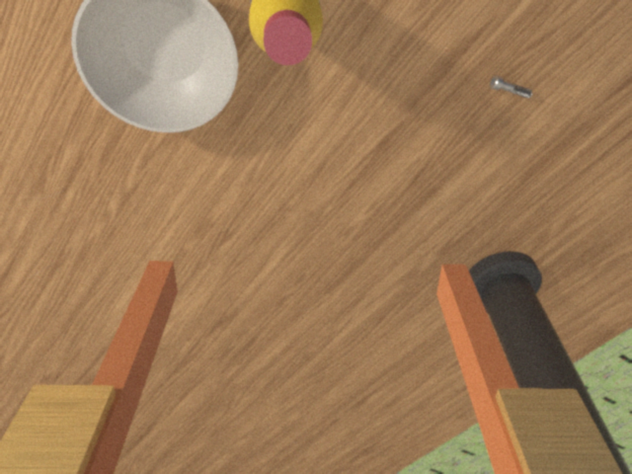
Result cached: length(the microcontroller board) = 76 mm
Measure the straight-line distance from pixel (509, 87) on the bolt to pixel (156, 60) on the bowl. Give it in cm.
Somewhere around 30.6 centimeters.
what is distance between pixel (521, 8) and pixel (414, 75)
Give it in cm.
About 10 centimeters.
